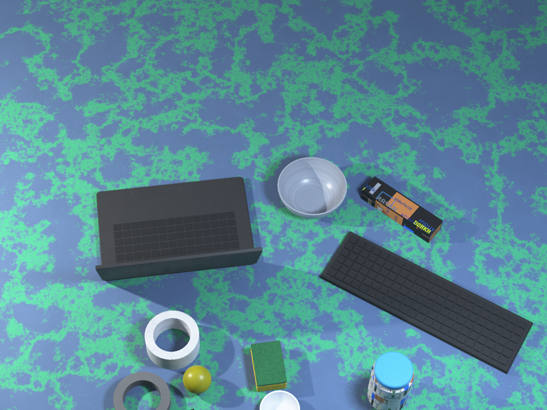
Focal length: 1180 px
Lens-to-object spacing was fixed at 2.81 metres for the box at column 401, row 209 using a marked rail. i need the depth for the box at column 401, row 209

2.81 metres.

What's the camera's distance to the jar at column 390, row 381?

About 2.47 metres.

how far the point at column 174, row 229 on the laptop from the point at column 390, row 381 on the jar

About 0.66 metres.

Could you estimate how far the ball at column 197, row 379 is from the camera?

About 2.54 metres.

